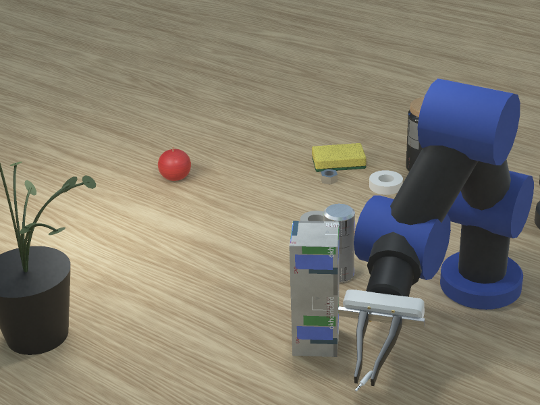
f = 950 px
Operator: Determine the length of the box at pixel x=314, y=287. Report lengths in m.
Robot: 0.22
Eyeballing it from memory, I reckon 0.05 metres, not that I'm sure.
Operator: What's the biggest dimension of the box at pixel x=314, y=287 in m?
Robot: 0.22
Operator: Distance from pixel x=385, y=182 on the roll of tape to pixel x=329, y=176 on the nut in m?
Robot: 0.12
